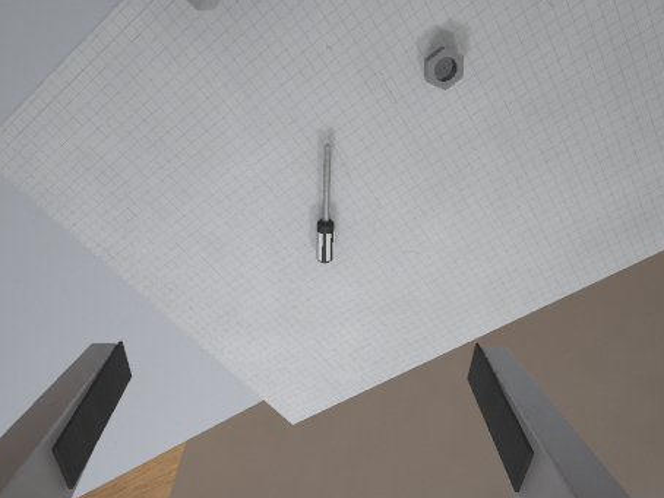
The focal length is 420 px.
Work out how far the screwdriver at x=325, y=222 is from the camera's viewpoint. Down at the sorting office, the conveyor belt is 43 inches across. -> 14.9 inches.
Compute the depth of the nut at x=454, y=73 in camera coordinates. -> About 12.7 inches from the camera.
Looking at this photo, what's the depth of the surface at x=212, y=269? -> Somewhere near 16.4 inches.
